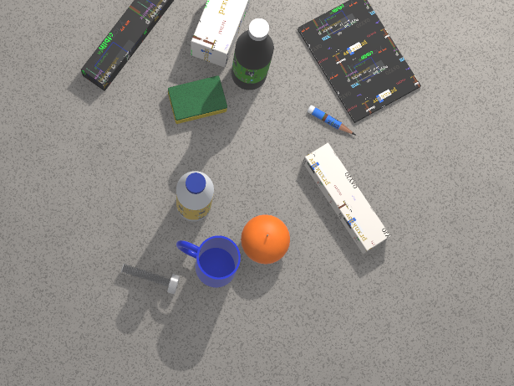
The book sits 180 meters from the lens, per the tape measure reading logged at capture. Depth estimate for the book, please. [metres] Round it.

That 180 meters doesn't fit this picture. I'd estimate 1.9 meters.

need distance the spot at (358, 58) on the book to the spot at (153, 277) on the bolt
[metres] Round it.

The distance is about 0.5 meters.

